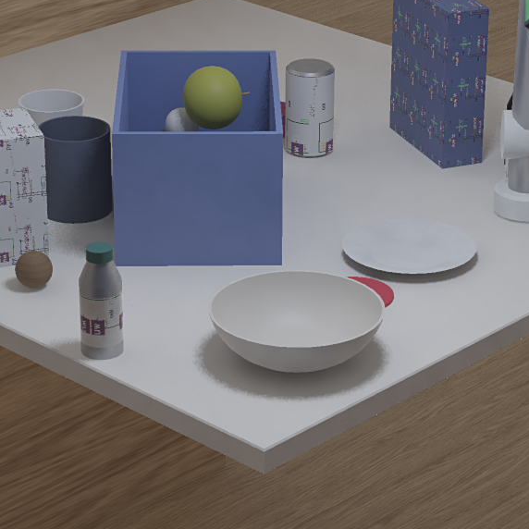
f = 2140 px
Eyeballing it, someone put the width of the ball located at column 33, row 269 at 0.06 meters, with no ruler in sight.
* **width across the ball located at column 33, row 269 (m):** 0.04
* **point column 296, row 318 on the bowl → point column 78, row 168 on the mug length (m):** 0.4
